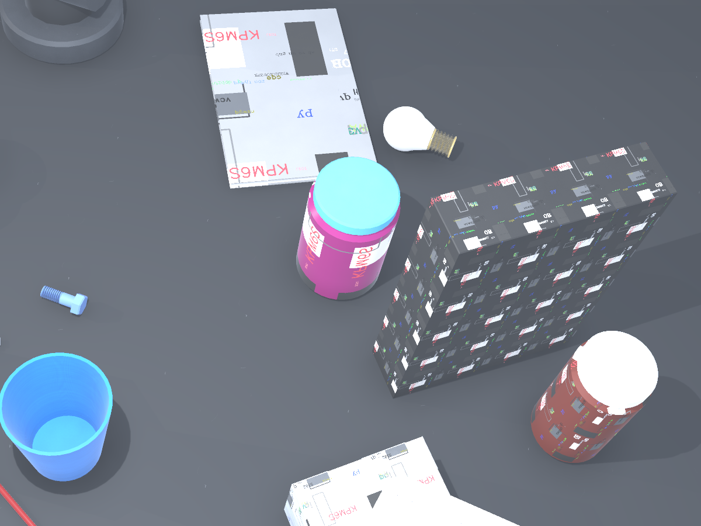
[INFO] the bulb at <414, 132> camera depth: 114.2 cm.
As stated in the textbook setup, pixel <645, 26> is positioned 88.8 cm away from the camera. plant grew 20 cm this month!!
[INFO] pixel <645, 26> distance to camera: 88.8 cm.
